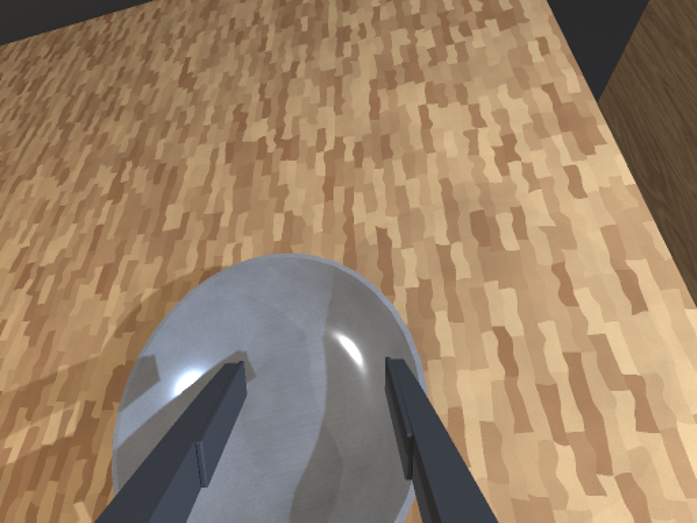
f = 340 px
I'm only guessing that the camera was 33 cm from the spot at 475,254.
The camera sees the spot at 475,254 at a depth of 23.8 cm.
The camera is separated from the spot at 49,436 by 24.9 cm.
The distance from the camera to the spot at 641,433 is 17.5 cm.
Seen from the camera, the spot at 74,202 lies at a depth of 36.2 cm.
